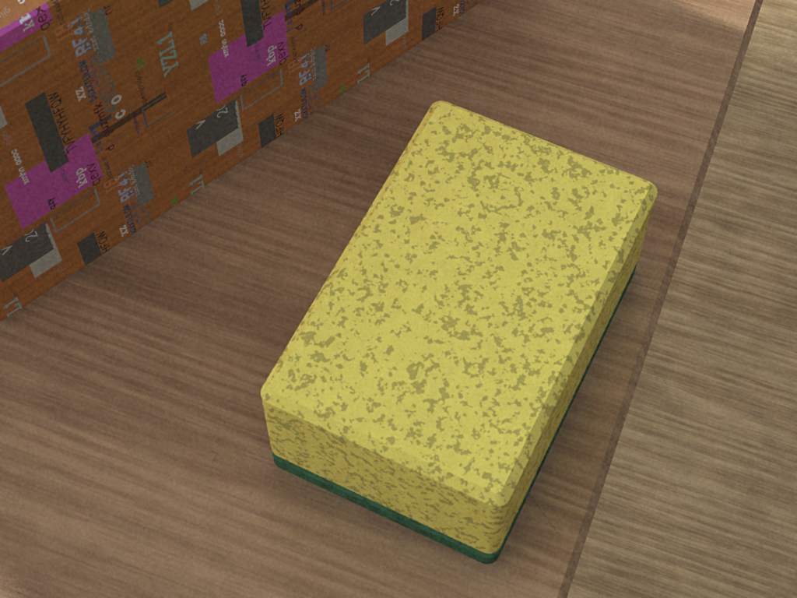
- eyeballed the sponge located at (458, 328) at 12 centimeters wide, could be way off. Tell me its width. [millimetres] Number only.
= 62
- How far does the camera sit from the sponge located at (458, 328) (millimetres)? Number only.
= 300
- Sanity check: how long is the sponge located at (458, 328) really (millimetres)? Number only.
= 92
